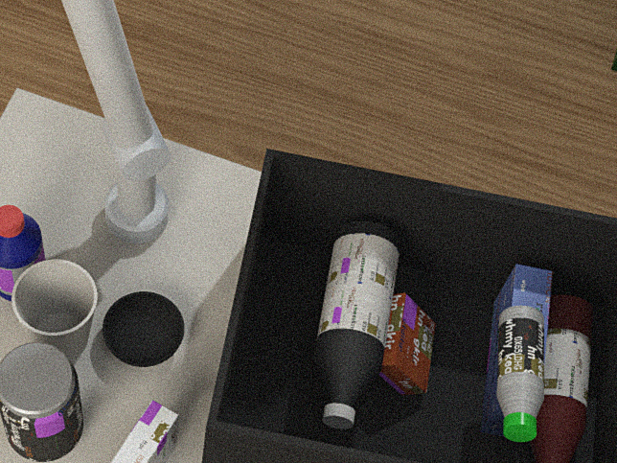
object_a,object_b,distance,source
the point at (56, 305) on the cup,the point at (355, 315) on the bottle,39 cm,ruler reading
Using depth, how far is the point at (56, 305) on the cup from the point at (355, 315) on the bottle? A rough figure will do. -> Straight line: 39 cm.
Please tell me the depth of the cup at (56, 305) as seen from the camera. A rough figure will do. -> The depth is 161 cm.
